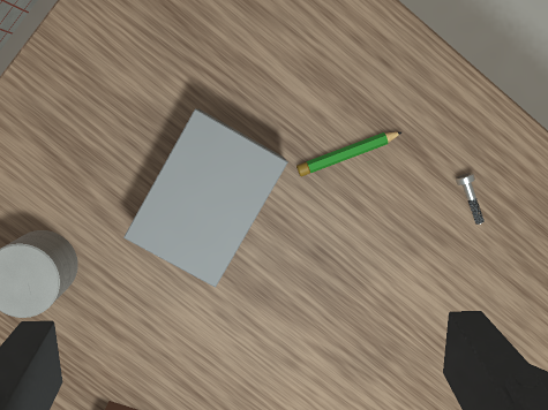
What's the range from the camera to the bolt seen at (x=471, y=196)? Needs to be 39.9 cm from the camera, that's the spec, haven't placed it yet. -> 50.4 cm
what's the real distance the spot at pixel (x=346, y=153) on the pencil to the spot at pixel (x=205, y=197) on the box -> 12.6 cm
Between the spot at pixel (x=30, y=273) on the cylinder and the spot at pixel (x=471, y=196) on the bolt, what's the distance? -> 35.8 cm
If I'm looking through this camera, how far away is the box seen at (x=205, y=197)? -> 44.5 cm
